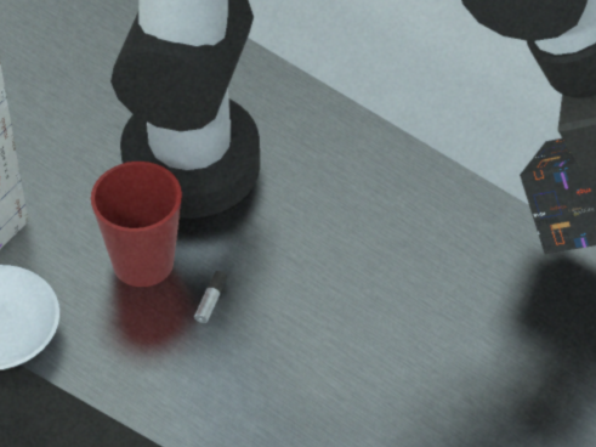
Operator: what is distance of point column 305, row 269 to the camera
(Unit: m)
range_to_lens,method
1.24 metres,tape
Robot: 1.24 metres
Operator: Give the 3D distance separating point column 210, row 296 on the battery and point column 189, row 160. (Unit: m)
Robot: approx. 0.09 metres
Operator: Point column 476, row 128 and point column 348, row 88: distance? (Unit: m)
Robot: approx. 0.13 metres
